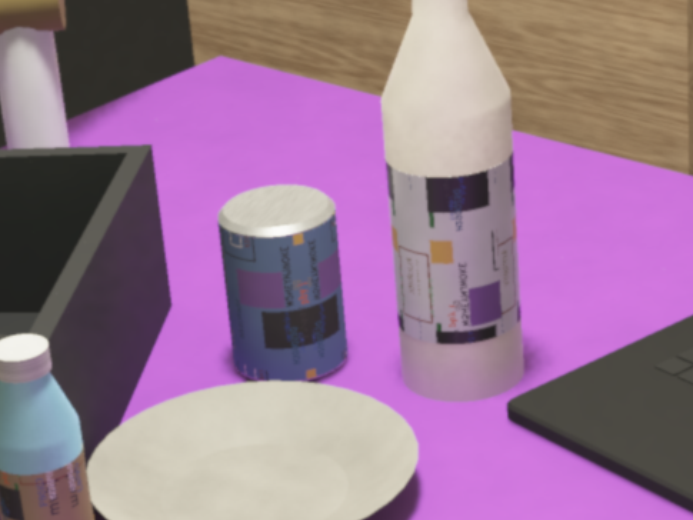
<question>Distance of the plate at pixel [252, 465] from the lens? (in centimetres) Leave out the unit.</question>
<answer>131.1</answer>
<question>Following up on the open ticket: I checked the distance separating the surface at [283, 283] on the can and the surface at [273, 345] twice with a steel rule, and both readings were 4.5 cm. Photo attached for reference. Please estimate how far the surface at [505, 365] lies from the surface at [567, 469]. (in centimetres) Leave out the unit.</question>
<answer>10.8</answer>
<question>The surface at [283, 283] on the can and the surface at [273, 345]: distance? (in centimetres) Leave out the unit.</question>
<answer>4.5</answer>
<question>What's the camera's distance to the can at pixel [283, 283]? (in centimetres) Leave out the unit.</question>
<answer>142.1</answer>
